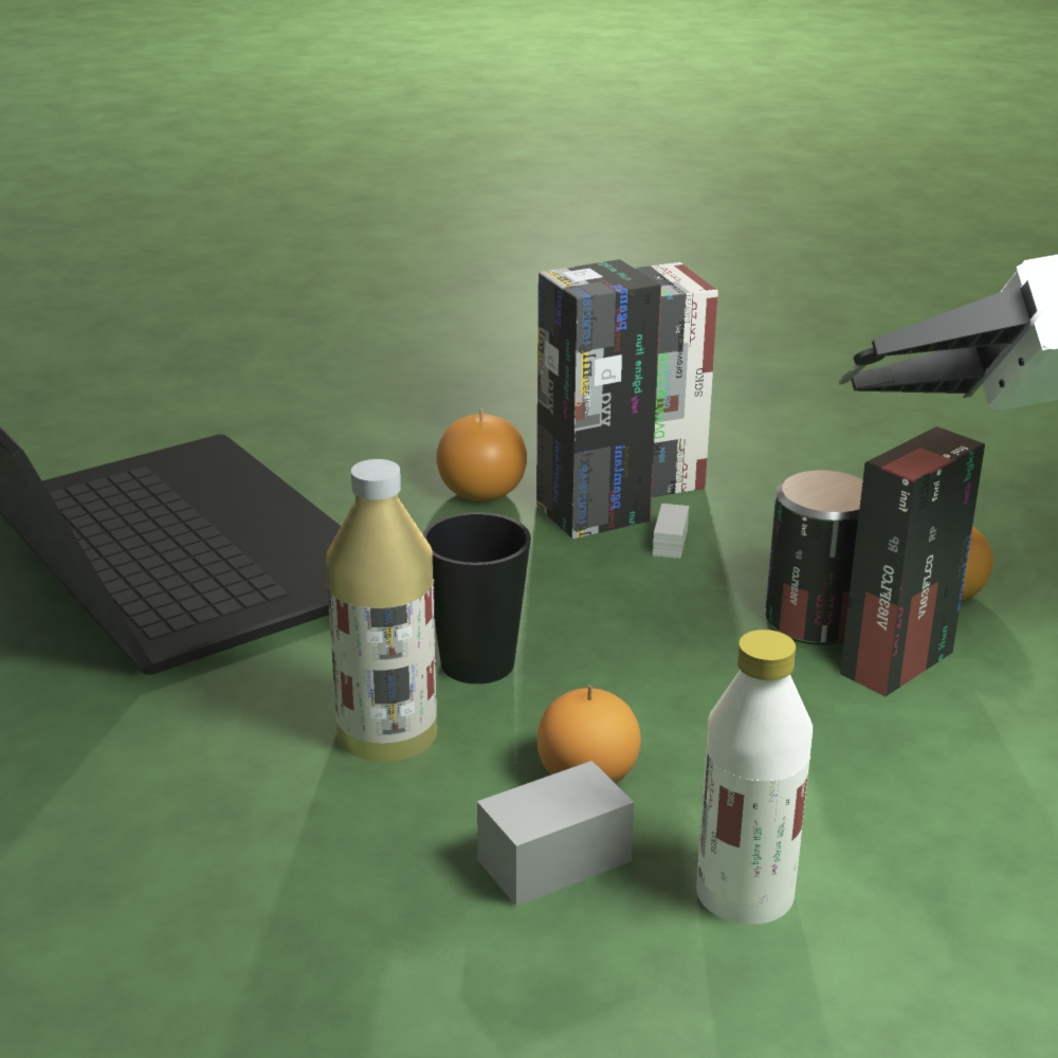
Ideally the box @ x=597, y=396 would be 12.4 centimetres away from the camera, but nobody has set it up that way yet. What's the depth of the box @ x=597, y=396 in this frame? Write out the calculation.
Actual span ≈ 21.9 cm
Opposite edges: (597, 532), (599, 263)
Apparent span = √((599 − 597)² + (532 − 263)²) = 269 px
Focal length ≈ 1610 px
Distance from the camera = focal length × actual span / apparent span = 1610 × 21.9 / 269 = 131.1 cm
